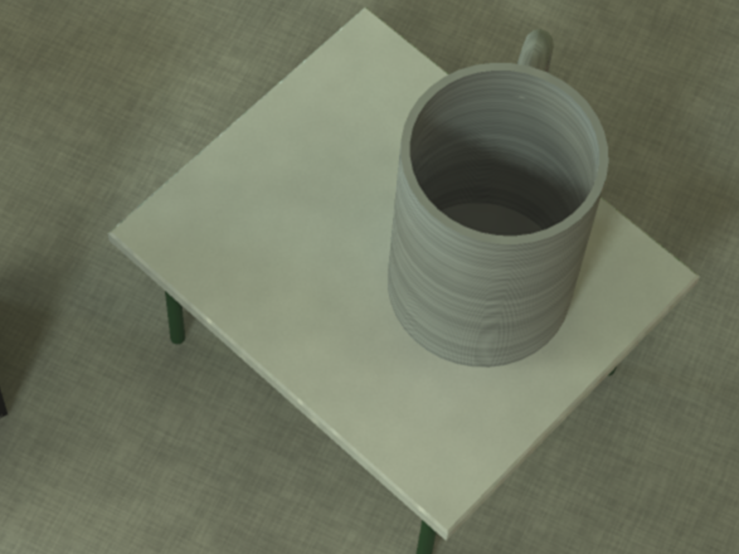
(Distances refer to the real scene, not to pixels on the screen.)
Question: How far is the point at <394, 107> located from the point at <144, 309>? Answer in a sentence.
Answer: They're about 14.2 cm apart.

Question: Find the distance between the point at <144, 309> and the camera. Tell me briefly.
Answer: About 87.4 cm from the camera.

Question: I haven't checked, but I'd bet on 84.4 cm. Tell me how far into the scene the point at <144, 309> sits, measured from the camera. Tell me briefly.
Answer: About 87.4 cm from the camera.

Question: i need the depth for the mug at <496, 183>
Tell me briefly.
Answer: About 77.9 cm from the camera.

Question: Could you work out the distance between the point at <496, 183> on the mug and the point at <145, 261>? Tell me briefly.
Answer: approx 13.3 cm

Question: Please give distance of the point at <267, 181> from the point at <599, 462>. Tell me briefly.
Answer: approx 17.9 cm

